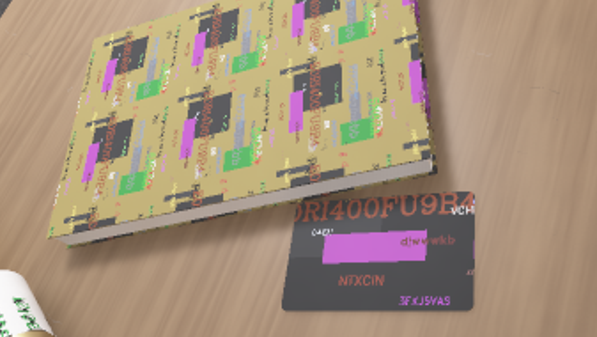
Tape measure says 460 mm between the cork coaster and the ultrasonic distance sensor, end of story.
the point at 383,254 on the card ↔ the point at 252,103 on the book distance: 111 mm
